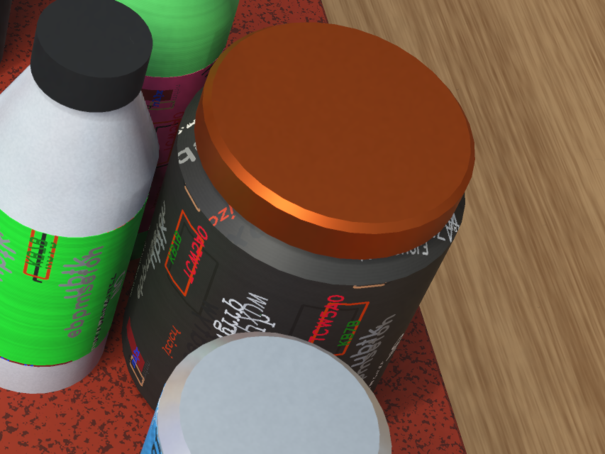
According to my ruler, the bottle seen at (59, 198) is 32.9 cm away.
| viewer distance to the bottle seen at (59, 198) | 32.9 cm. |
